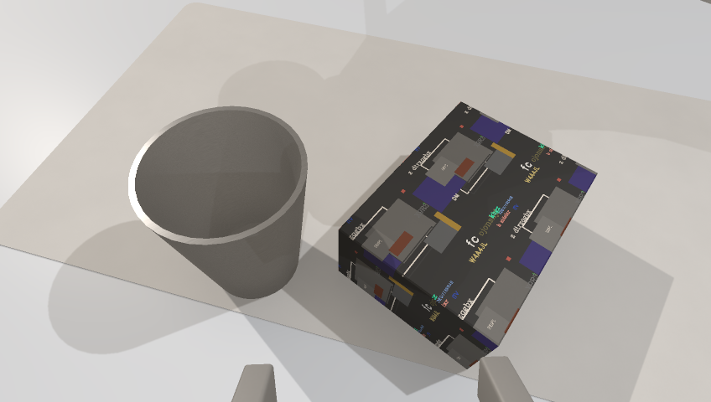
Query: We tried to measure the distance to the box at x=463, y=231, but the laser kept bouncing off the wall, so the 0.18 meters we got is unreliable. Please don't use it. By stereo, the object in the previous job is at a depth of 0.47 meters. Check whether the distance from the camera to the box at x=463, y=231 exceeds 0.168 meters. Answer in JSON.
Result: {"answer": true}
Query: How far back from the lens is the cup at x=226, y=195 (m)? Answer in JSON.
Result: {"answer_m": 0.261}
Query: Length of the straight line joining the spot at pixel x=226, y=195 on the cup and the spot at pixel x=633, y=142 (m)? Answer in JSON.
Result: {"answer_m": 0.347}
